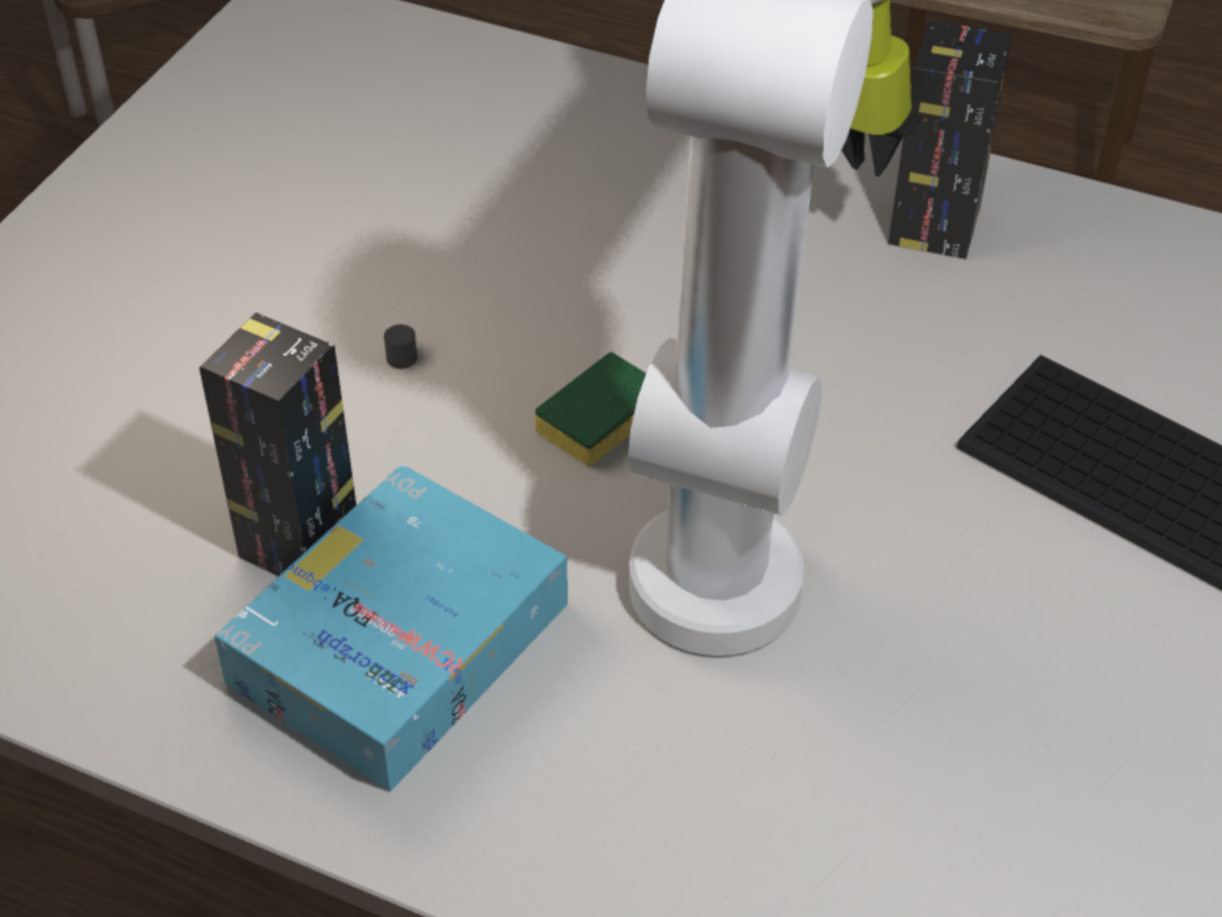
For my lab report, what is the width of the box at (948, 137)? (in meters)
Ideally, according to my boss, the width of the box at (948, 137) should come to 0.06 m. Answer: Somewhere near 0.07 m.
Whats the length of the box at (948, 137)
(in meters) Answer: It's about 0.21 m long.
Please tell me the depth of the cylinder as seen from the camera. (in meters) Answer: Estimated at 1.62 m.
